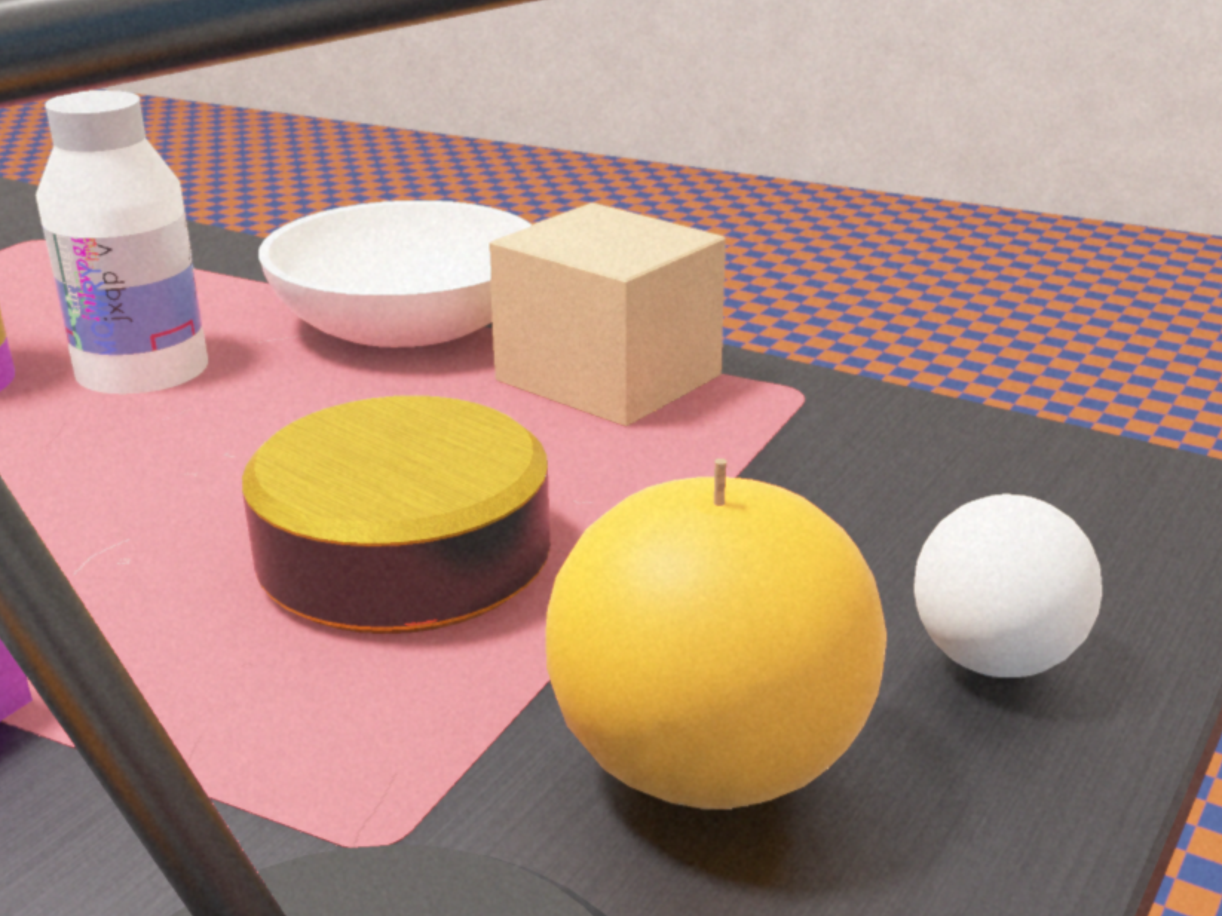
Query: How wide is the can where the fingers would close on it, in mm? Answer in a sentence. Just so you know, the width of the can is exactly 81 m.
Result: I think there's been a mix-up: it looks like 81 mm, not 81 m.
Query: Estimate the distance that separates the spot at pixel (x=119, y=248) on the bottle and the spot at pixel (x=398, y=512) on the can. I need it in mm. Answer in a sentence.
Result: I'd say 190 mm.
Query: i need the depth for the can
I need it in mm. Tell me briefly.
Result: Estimated at 378 mm.
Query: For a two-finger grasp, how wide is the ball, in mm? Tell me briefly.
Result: 45 mm
